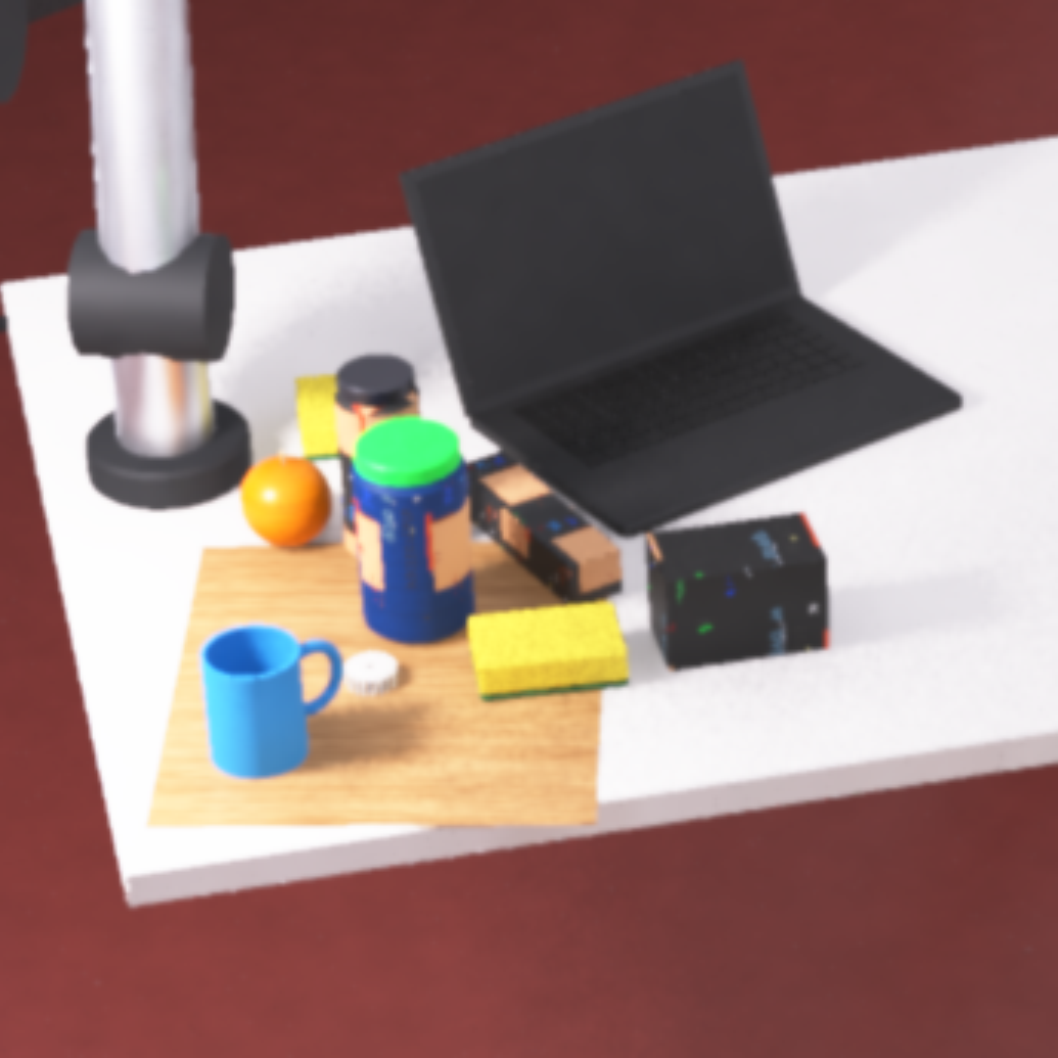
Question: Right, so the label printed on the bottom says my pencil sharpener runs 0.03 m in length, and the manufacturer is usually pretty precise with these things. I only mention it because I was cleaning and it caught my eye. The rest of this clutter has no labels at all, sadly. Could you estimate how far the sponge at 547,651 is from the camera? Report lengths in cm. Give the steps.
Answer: Real size ~ 10.7 cm
Opposite edges: (475, 659), (624, 643)
Apparent size = sqrt((624 - 475)**2 + (659 - 643)**2) = 150 px
Focal length ~ 4260 px
Depth = focal length * real size / apparent size = 4260 * 10.7 / 150 = 303.9 cm
